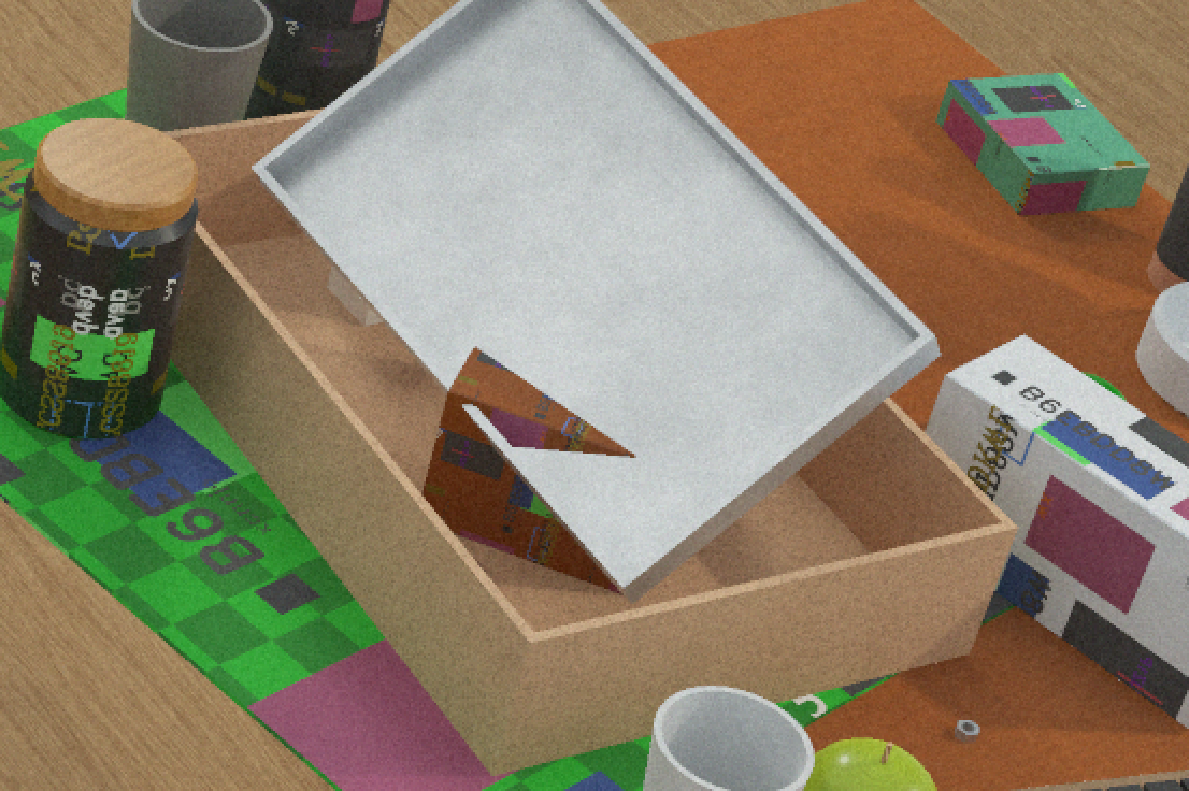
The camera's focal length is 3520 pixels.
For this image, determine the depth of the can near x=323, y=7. The depth is 1.77 m.
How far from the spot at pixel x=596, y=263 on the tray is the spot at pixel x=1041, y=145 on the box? ~0.44 m
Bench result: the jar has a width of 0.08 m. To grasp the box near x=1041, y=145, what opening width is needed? 0.11 m
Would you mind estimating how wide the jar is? I'll go with the given 0.08 m.
